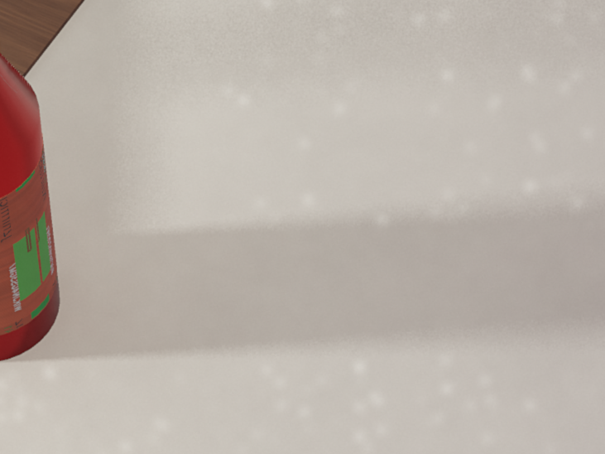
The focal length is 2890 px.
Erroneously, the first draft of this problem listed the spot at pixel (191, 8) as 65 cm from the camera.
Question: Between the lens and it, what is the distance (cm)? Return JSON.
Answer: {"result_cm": 107.8}

